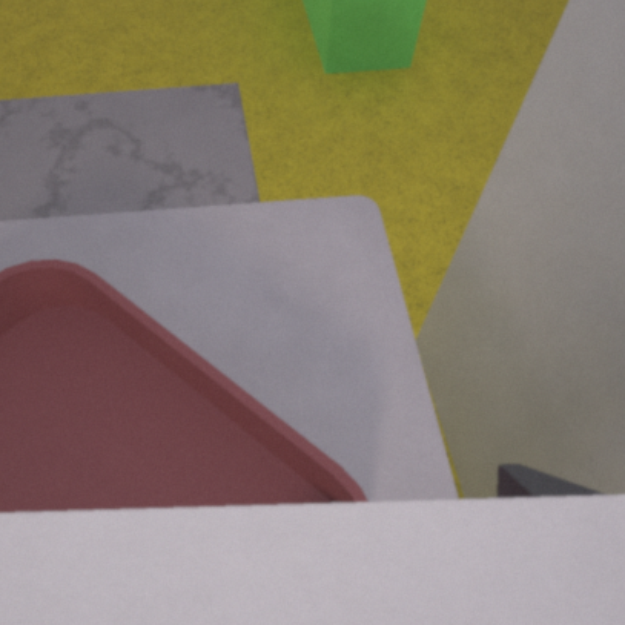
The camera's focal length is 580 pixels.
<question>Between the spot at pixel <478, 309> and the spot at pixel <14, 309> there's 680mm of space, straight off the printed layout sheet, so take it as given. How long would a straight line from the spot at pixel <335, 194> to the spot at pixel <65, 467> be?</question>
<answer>Straight line: 1145mm.</answer>
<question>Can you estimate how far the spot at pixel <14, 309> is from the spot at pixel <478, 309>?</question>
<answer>I get 680mm.</answer>
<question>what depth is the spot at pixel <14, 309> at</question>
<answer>414mm.</answer>
